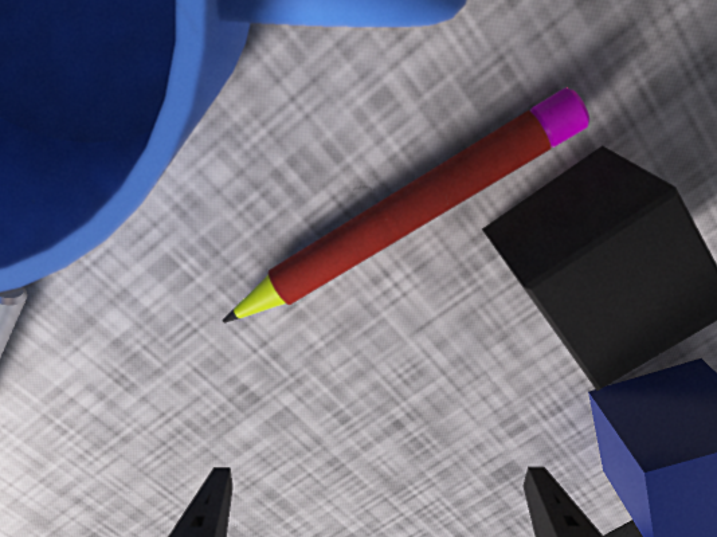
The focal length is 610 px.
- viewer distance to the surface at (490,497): 210 mm.
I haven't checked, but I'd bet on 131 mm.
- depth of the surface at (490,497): 210 mm.
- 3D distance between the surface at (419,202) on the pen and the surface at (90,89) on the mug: 81 mm.
